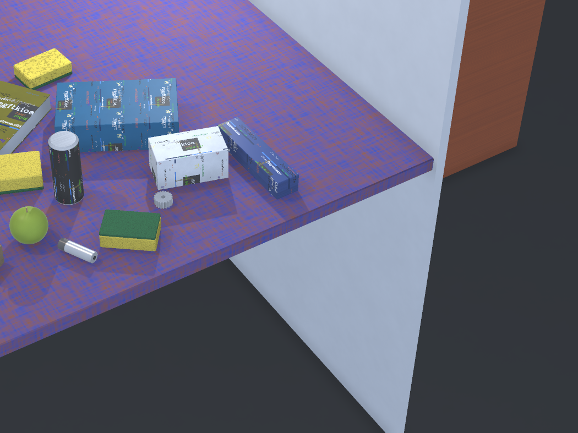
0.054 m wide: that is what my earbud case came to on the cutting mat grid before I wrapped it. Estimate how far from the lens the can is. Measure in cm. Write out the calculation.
True span: about 5.3 cm
Opposite edges: (51, 169), (81, 166)
Apparent span = sqrt((81 - 51)^2 + (169 - 166)^2) = 30 px
Focal length: about 1270 px
Depth = focal length * true span / apparent span = 1270 * 5.3 / 30 = 224.4 cm
